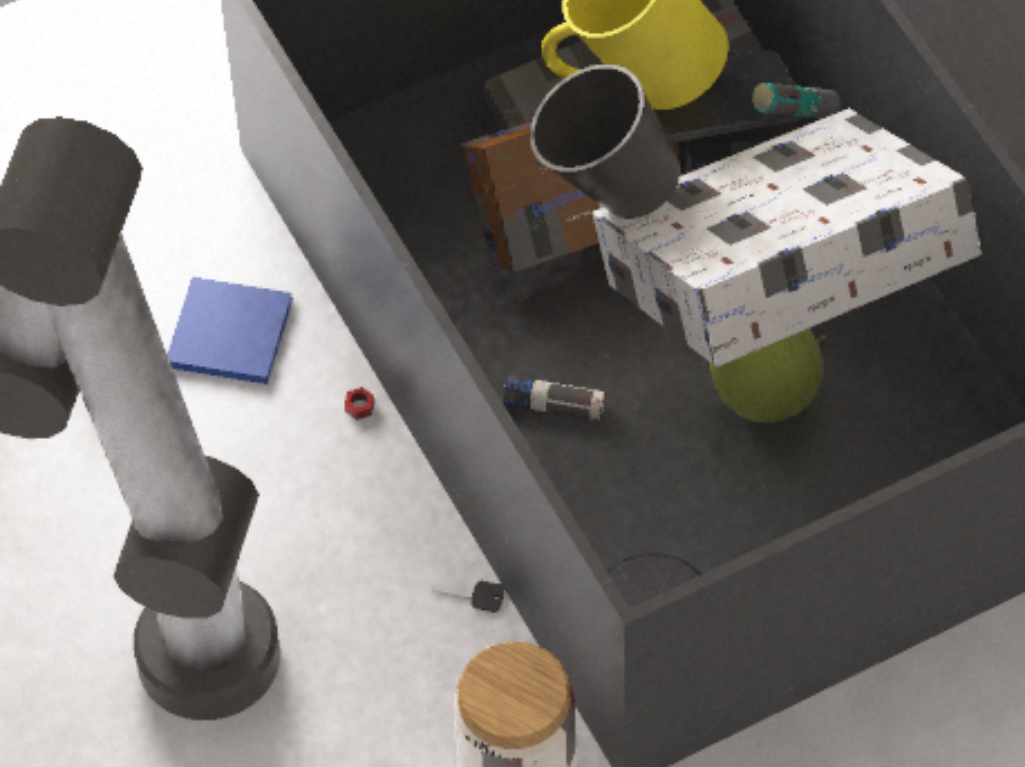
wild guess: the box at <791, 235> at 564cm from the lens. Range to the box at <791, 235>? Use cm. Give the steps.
Real span ~ 23.5 cm
Edges: (630, 299), (949, 169)
Apparent span = sqrt((949 - 630)**2 + (299 - 169)**2) = 344 px
Focal length ~ 3790 px
Depth = focal length * real span / apparent span = 3790 * 23.5 / 344 = 258.9 cm
